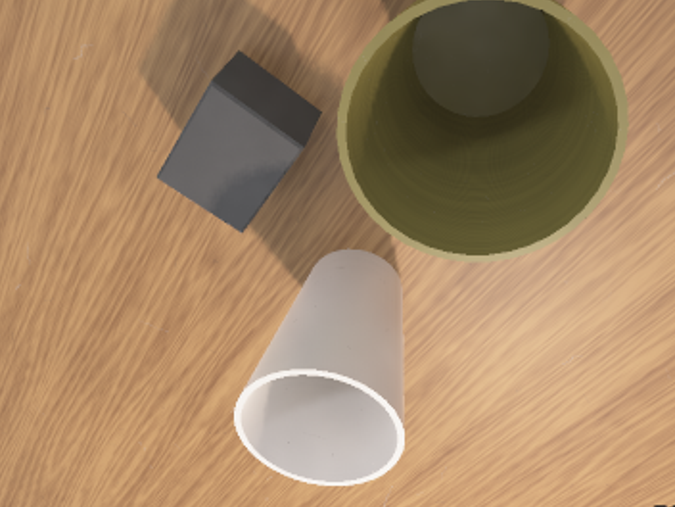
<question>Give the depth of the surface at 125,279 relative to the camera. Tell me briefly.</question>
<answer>The surface at 125,279 is at a depth of 395mm.</answer>
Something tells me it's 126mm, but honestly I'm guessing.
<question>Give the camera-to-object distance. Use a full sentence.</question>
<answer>The z-distance from the camera to the surface at 125,279 is 395mm.</answer>
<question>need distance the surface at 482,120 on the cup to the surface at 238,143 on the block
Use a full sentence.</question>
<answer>The straight-line distance between the surface at 482,120 on the cup and the surface at 238,143 on the block is 107mm.</answer>
